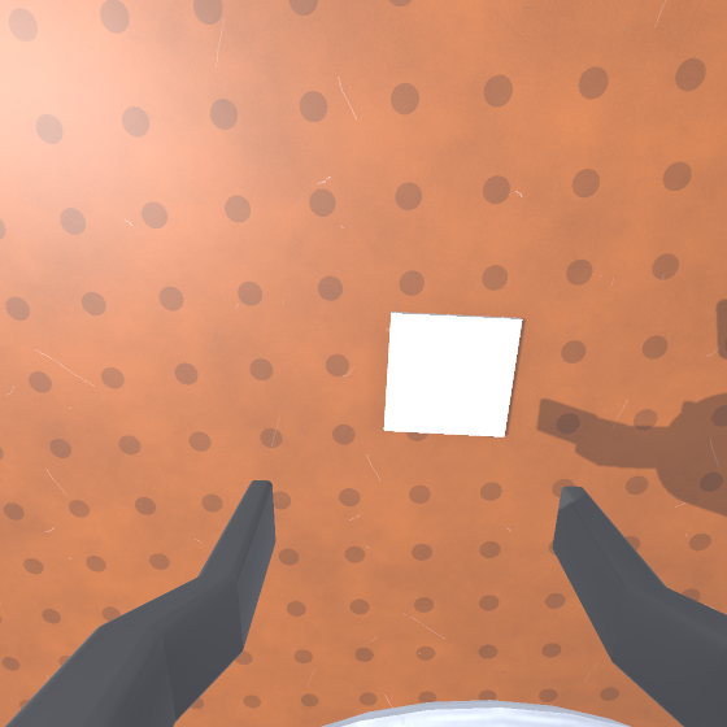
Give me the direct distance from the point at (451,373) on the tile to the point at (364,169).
about 108 mm

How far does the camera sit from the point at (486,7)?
about 198 mm

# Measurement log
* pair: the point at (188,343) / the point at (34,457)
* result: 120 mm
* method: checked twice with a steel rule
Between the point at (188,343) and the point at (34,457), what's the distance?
120 mm

